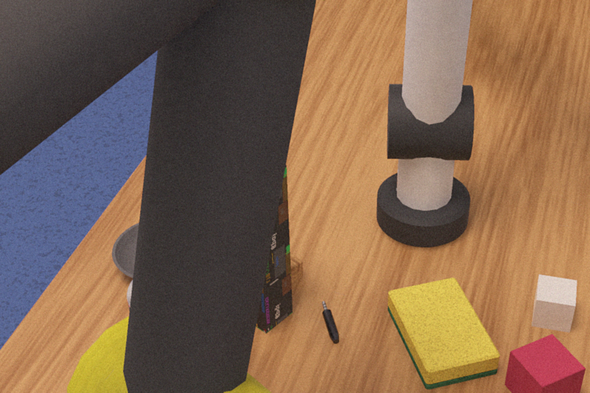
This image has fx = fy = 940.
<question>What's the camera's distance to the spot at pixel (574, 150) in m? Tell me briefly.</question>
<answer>Close to 1.06 meters.</answer>
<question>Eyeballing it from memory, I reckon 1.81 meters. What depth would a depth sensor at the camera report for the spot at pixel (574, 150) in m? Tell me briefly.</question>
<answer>I'd say 1.06 meters.</answer>
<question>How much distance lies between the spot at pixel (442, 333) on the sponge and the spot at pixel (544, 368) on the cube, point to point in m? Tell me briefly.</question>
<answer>They're about 0.09 meters apart.</answer>
